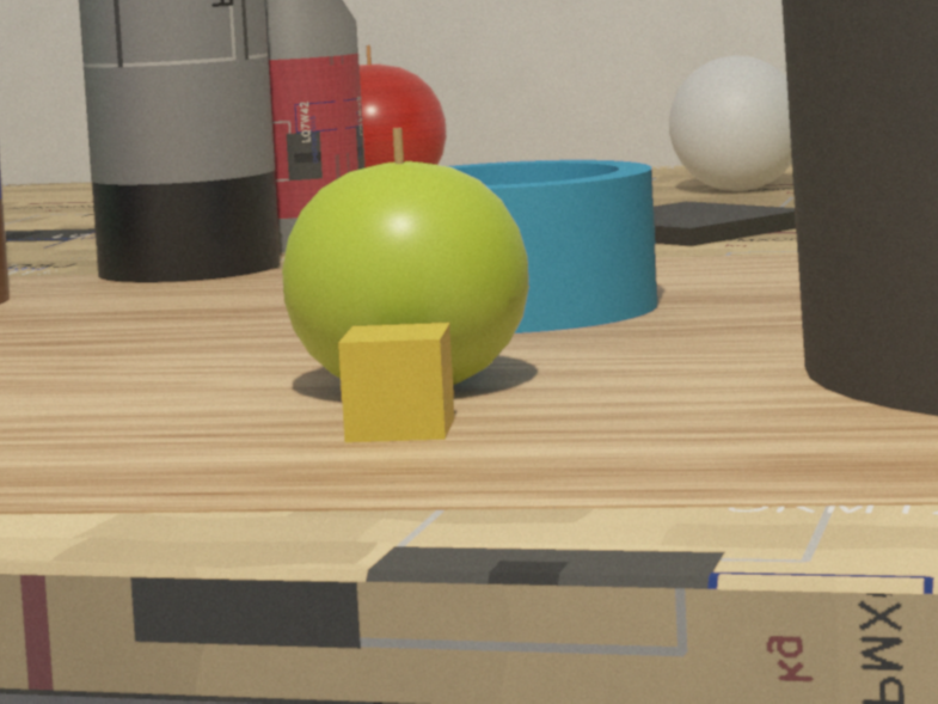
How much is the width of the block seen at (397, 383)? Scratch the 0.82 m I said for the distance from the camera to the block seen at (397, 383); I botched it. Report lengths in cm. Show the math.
Distance from the camera ≈ 60.1 cm
Edge pixels: (342, 386), (451, 380)
Size in pixels = √((451 - 342)² + (386 - 380)²) = 109 px
Focal length ≈ 2330 px
Real size = distance from the camera × size in pixels / focal length = 60.1 × 109 / 2330 = 2.8 cm
